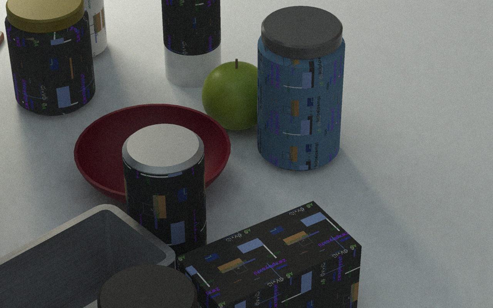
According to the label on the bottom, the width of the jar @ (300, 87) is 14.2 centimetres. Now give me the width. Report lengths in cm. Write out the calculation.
Actual size ~ 14.2 cm, as given
So the width is 14.2 cm.
